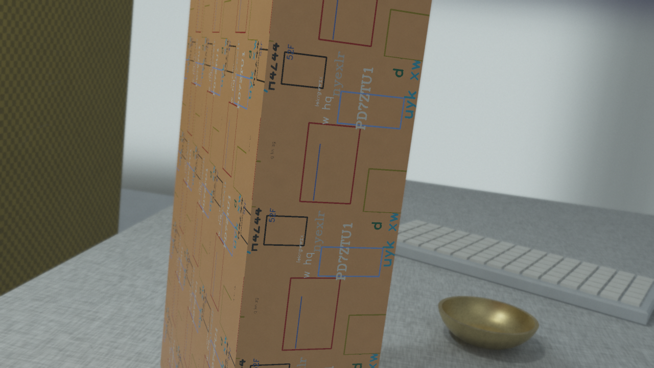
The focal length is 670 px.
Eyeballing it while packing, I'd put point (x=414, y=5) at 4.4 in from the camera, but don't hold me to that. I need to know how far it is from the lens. approximately 8.8 in
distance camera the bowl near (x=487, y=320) approximately 22 in
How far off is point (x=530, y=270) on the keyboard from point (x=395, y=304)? approximately 7.1 in
